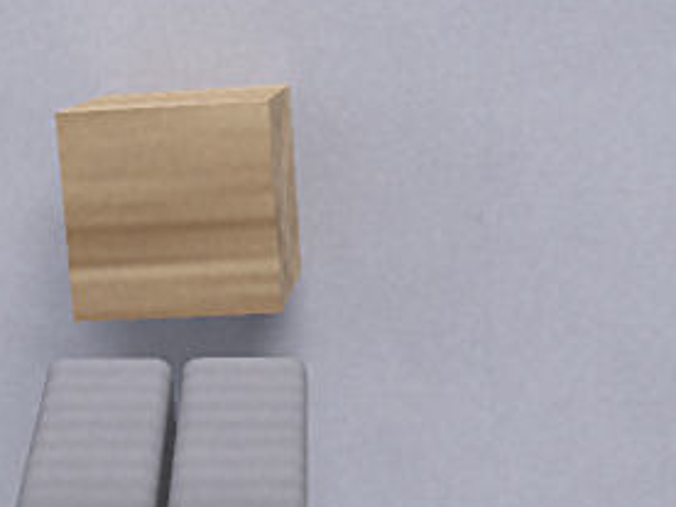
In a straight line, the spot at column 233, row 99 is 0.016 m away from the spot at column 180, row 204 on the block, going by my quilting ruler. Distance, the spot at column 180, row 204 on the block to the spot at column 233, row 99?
0.016 m.

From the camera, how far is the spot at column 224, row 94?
0.21 m.

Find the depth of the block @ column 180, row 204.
0.198 m.

